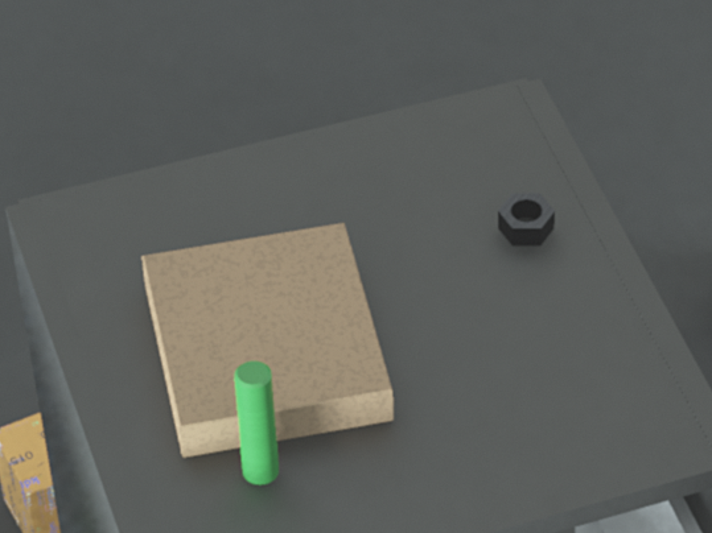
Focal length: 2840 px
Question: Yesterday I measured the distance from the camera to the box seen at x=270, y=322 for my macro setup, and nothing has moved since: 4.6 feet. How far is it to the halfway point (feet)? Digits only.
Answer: 2.3

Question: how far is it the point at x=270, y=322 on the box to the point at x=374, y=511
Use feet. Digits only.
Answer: 0.4

